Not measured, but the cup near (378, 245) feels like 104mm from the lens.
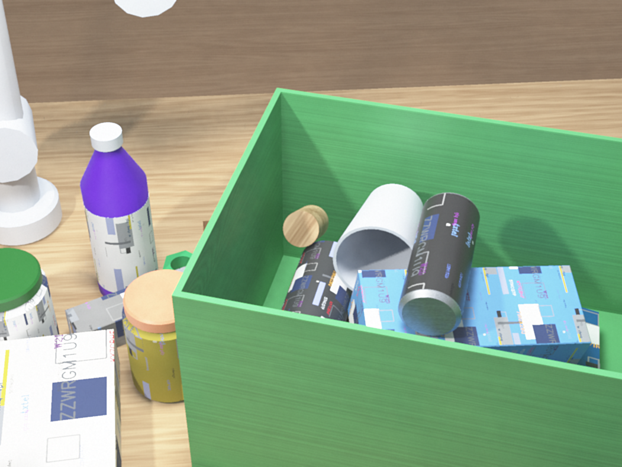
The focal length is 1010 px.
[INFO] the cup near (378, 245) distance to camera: 996mm
